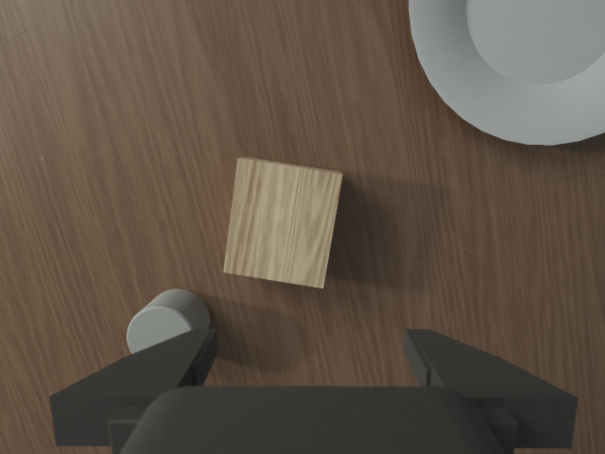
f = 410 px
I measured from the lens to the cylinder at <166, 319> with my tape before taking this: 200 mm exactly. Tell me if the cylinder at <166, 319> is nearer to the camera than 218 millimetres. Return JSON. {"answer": true}
